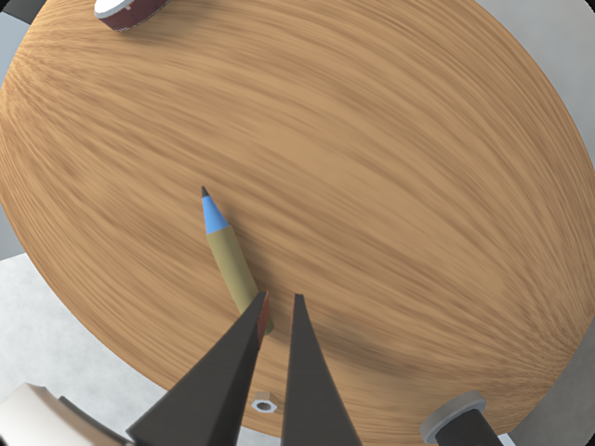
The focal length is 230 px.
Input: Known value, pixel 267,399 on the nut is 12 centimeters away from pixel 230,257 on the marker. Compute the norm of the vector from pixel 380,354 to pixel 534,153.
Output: Approx. 21.7 centimeters.
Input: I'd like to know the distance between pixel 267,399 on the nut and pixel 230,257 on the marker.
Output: 12 centimeters.
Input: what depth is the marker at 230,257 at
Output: Approx. 11.3 centimeters.
